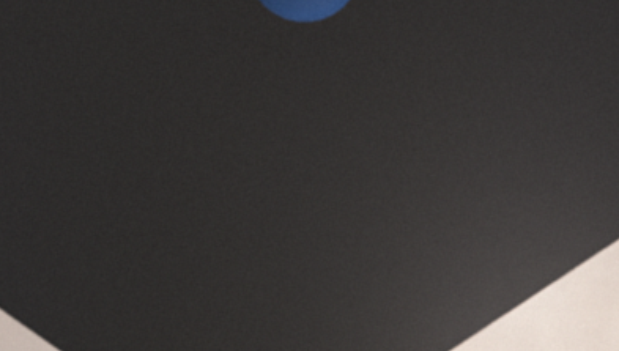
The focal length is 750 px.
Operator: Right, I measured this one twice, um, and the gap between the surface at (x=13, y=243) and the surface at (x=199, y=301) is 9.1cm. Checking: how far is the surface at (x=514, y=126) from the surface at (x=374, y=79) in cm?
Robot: 6.6
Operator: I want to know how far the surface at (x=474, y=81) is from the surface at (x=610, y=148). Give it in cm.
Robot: 7.2
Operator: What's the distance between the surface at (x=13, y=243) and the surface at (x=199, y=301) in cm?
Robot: 9.1
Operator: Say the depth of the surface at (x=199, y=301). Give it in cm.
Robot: 37.5
